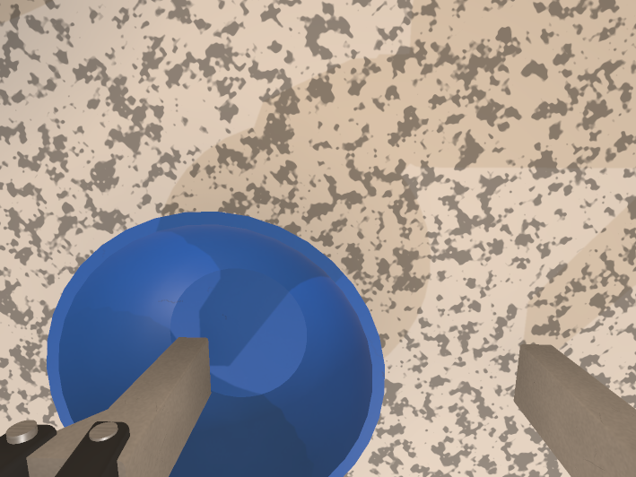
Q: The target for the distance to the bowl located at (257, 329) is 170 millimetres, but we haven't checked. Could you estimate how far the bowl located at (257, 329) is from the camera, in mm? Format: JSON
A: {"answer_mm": 122}
